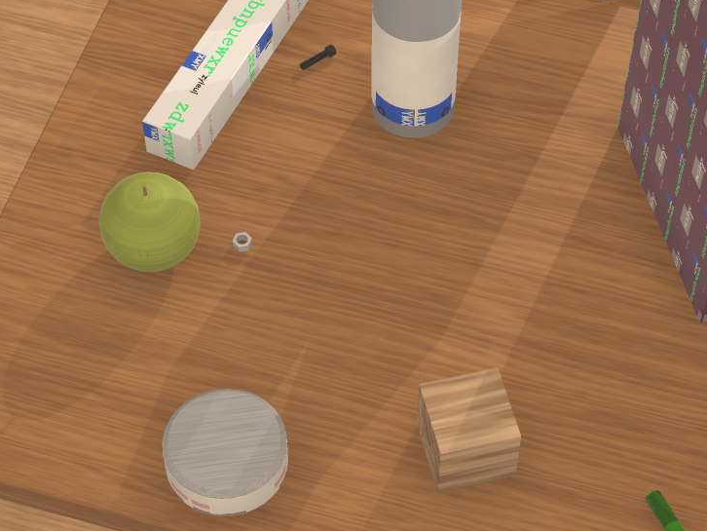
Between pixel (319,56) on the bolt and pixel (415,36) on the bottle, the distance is 0.15 m.
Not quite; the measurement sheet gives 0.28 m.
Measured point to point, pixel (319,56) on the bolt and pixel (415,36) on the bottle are 0.28 m apart.
